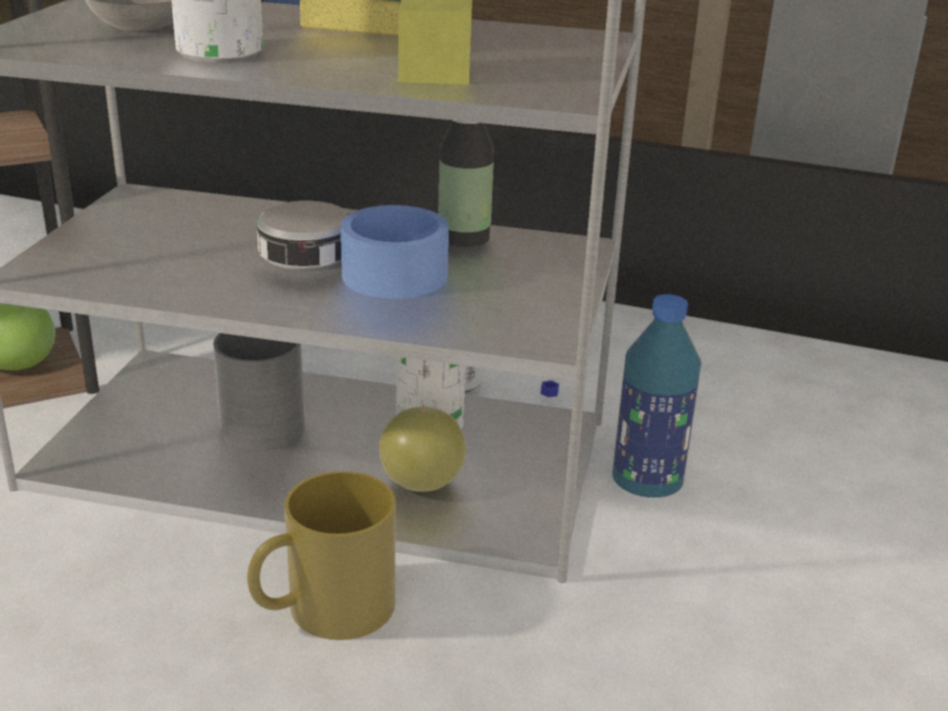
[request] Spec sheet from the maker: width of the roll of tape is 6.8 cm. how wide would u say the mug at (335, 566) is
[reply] 8.2 cm
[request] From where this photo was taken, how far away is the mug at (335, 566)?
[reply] 65.2 cm
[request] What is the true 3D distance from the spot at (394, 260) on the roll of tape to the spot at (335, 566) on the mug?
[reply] 19.5 cm
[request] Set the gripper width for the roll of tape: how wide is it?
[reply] 6.8 cm
